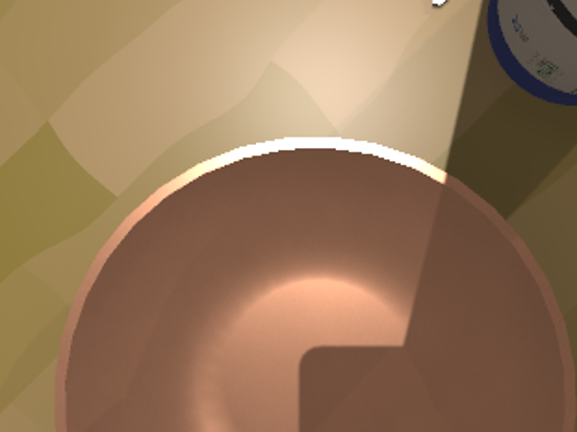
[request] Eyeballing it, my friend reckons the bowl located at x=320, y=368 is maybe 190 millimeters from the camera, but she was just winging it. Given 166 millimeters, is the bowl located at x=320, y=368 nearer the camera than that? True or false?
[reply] False.
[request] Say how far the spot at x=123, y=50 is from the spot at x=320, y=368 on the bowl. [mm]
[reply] Just about 121 millimeters.
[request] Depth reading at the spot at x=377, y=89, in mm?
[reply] Roughly 210 millimeters.
